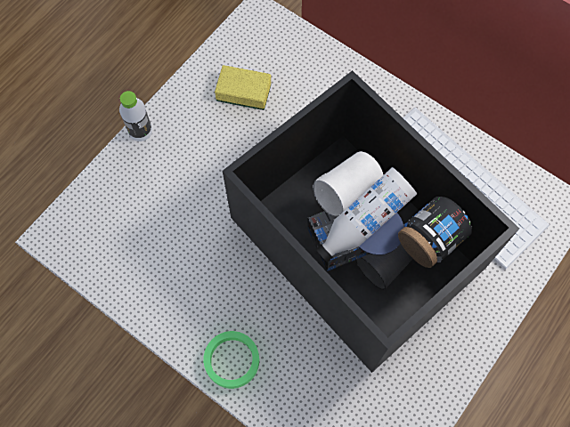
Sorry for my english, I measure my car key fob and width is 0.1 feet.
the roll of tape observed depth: 4.4 feet
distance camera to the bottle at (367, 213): 4 feet
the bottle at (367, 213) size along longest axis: 0.6 feet
